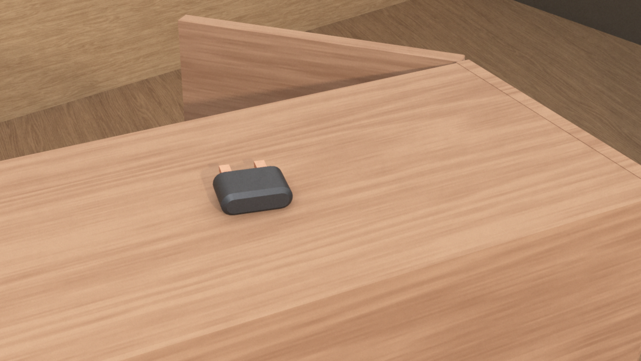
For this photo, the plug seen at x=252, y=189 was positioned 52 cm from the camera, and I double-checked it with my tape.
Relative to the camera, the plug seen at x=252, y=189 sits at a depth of 52 cm.
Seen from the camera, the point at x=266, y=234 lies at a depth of 51 cm.
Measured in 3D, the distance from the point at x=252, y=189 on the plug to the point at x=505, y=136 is 17 cm.
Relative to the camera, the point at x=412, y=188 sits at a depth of 55 cm.
